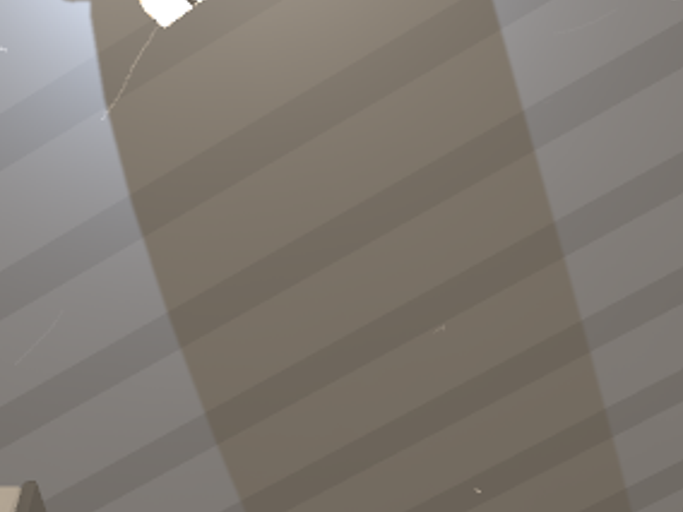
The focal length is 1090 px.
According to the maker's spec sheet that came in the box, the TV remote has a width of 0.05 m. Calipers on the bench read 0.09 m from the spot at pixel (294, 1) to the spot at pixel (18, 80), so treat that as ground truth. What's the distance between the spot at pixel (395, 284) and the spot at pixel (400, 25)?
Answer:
I get 0.09 m.
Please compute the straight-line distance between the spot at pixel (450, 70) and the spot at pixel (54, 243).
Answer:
0.15 m
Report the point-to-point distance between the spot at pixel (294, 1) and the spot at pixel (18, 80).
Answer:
The stated value is 0.09 m.
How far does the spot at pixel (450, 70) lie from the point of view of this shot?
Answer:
The depth is 0.37 m.
